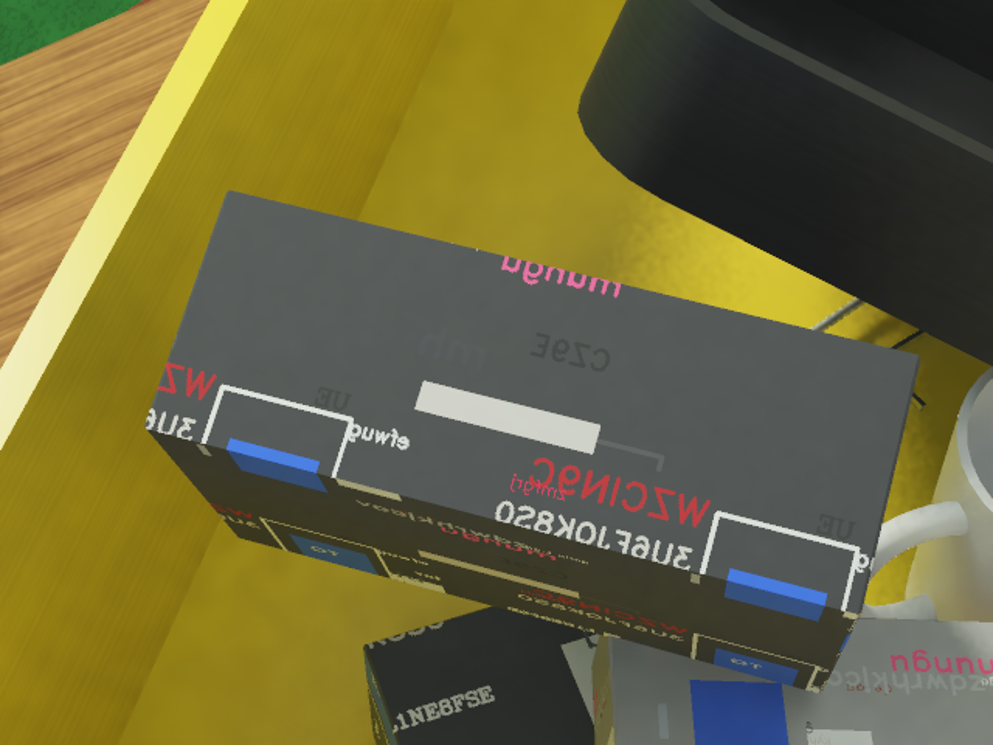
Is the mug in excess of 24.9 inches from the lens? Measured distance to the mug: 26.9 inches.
yes
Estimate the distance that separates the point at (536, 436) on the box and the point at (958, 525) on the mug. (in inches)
~8.5 inches
